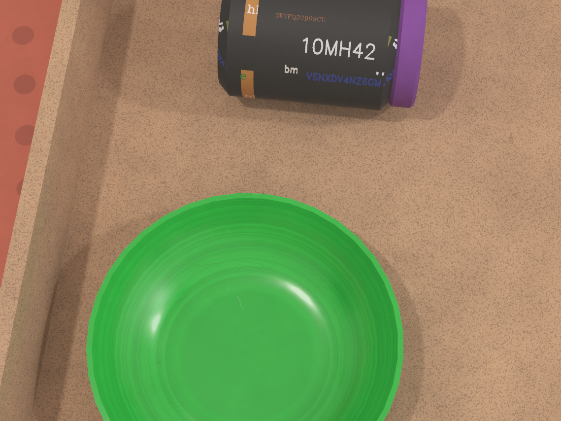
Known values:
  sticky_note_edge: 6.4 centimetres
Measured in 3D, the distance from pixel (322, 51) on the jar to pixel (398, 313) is 15.3 centimetres.
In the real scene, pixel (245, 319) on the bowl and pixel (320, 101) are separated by 13.6 centimetres, point to point.
